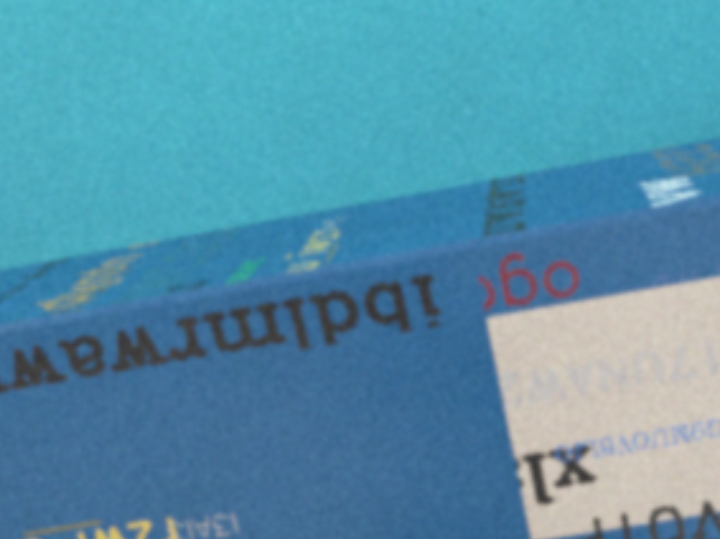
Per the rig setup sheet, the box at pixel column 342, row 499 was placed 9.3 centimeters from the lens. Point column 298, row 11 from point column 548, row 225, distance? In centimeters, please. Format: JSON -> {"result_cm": 3.8}
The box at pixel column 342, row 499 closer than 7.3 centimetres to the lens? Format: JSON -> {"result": false}
